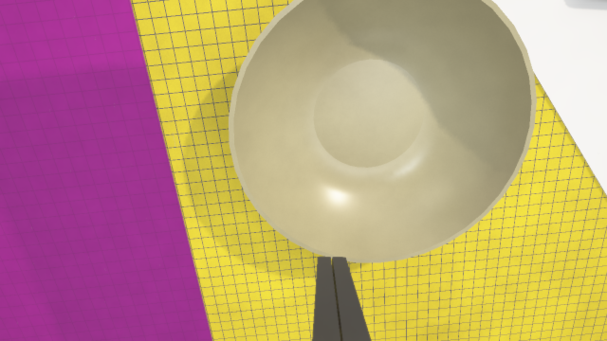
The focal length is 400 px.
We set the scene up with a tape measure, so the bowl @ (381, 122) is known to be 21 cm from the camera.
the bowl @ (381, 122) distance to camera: 21 cm
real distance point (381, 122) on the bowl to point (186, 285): 97 cm
